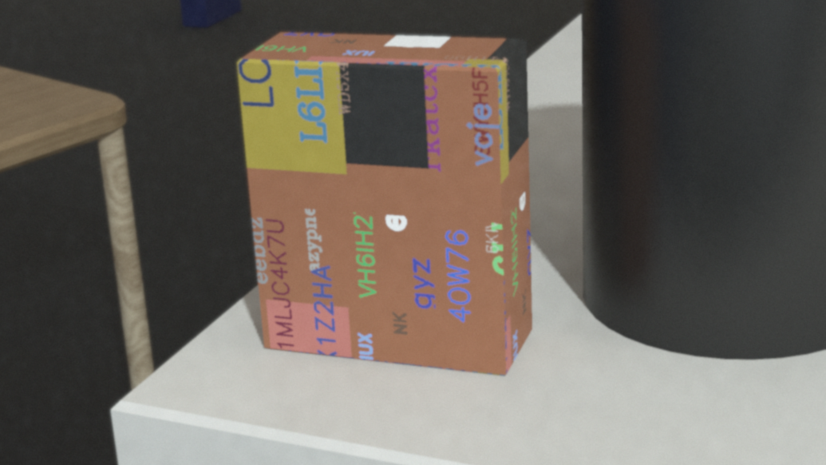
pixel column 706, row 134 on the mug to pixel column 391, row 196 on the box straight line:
77 mm
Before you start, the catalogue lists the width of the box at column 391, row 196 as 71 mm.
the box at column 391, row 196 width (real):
71 mm
